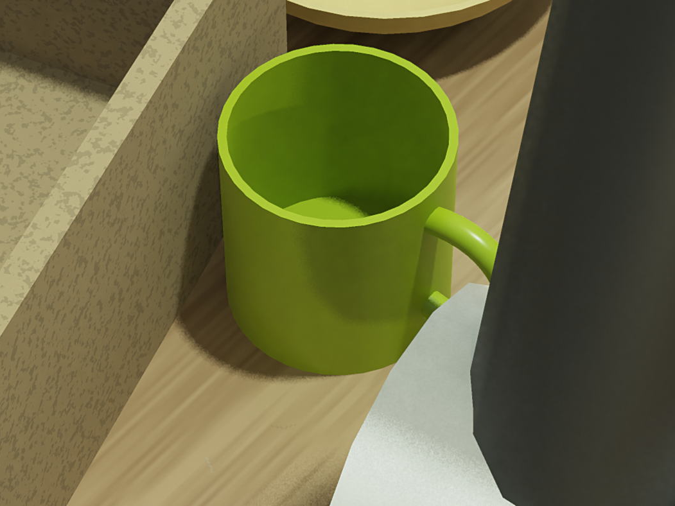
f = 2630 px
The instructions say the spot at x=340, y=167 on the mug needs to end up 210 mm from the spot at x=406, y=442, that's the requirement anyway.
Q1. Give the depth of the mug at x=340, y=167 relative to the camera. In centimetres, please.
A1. 93.7 cm

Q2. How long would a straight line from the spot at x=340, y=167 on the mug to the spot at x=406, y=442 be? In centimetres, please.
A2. 27.2 cm

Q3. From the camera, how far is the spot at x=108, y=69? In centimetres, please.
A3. 97.7 cm

